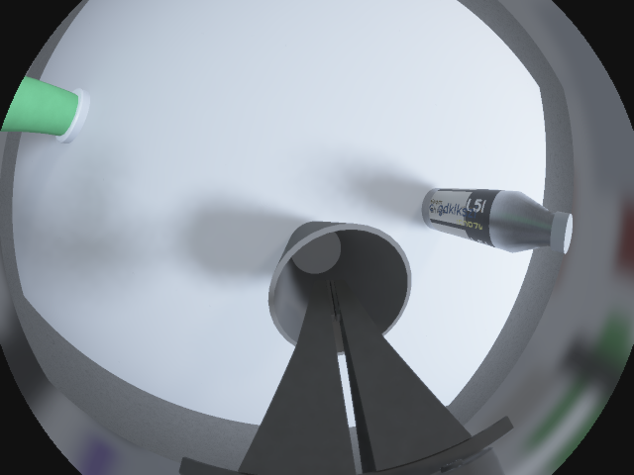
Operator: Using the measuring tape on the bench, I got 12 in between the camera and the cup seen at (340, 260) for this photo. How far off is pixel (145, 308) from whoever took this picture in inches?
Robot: About 11.1 in
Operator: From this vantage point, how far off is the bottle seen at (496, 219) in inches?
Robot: About 6.8 in
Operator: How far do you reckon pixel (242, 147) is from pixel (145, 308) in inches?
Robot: About 13.4 in
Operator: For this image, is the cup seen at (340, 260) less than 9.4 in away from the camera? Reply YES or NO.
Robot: NO
